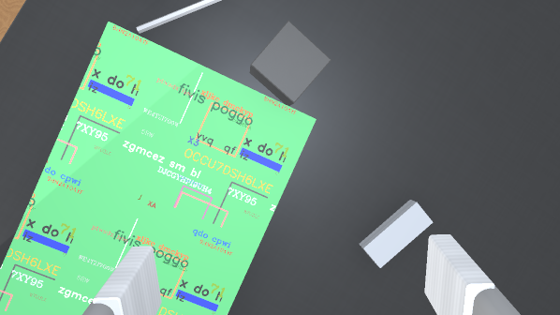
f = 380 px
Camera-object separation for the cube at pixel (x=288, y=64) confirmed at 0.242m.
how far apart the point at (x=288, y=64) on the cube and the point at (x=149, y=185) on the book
I get 0.119m.
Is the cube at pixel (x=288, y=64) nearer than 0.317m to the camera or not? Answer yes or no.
Yes
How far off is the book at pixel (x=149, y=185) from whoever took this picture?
Depth: 0.25m.
